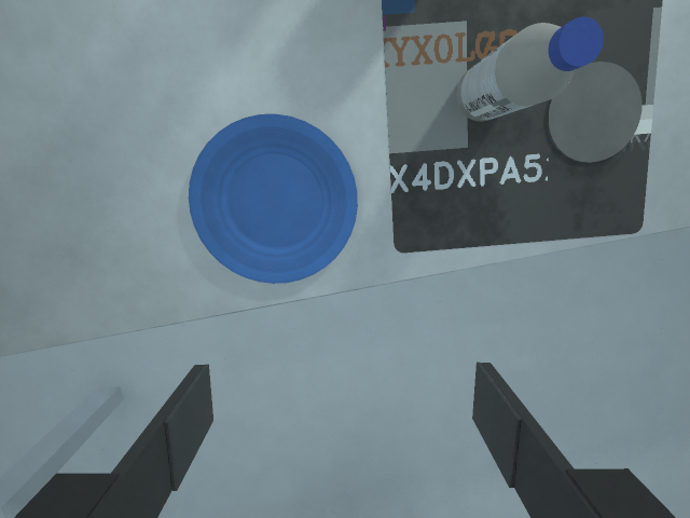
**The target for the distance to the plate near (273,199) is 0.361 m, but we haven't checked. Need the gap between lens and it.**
approx. 0.437 m

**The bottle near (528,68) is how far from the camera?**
approx. 0.292 m

